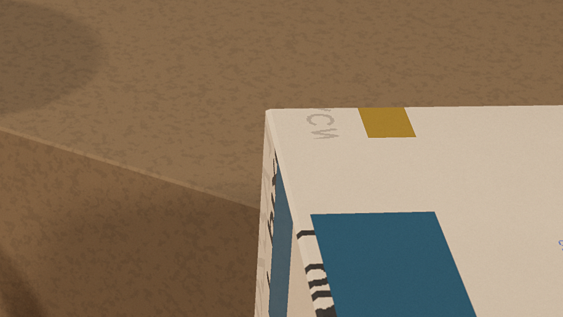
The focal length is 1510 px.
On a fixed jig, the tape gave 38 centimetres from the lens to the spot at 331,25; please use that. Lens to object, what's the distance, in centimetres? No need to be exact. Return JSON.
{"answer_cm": 38}
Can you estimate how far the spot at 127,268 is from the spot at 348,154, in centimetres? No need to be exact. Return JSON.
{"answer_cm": 14}
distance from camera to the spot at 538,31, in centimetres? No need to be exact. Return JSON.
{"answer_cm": 38}
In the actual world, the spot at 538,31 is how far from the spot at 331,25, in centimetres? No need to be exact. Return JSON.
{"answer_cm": 5}
